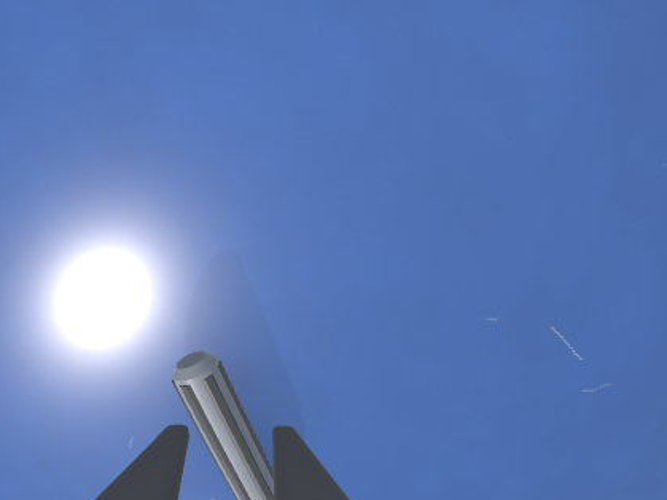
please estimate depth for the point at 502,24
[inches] 6
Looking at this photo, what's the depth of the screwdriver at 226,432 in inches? 7
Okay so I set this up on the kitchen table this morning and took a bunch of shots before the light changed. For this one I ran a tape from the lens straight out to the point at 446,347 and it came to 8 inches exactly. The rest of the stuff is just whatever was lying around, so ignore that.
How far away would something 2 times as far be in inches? 16
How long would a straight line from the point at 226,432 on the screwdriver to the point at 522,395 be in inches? 5
